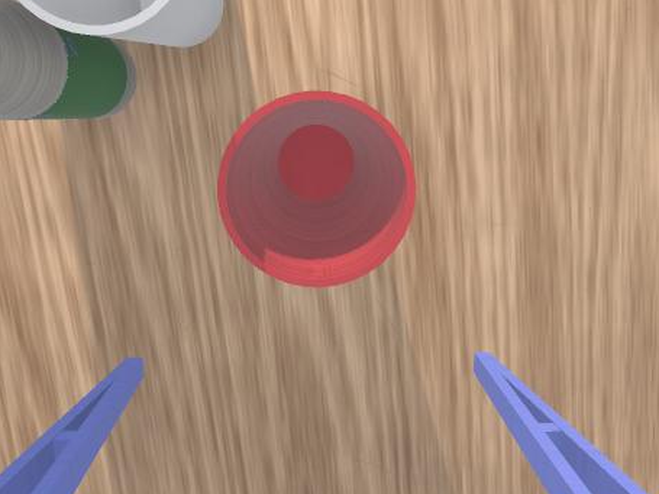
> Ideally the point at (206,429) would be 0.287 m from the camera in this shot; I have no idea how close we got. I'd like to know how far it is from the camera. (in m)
~0.33 m
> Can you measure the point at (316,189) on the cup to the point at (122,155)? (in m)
~0.109 m
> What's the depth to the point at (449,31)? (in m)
~0.275 m
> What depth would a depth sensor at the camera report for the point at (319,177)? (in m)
~0.289 m
